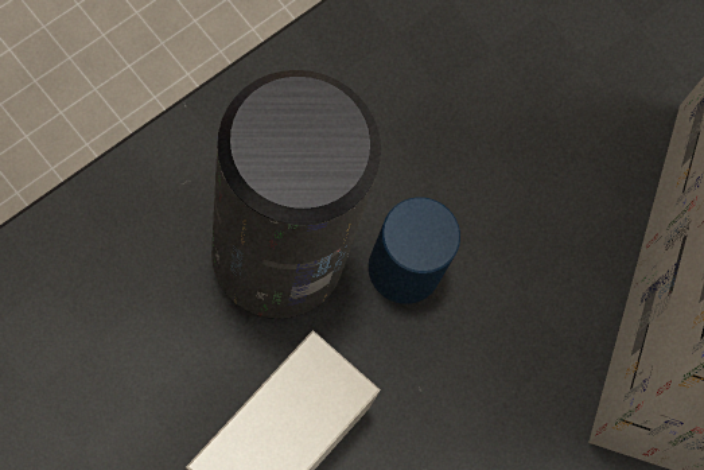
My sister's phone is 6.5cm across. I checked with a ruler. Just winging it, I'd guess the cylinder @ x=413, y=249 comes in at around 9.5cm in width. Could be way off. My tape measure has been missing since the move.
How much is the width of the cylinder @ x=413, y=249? approx. 2.9cm
